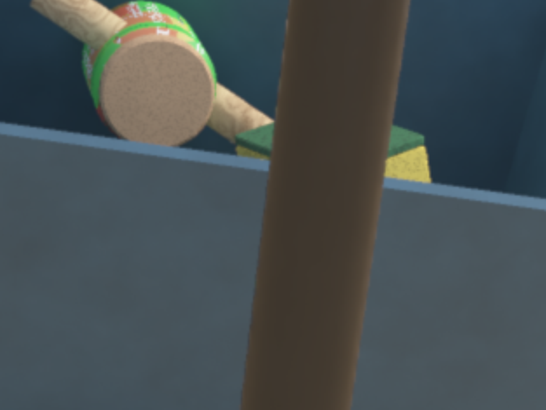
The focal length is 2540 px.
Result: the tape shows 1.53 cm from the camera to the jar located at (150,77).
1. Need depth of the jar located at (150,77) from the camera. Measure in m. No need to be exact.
It looks closer to 1.53 m, so I'd double-check that 1.53 cm.
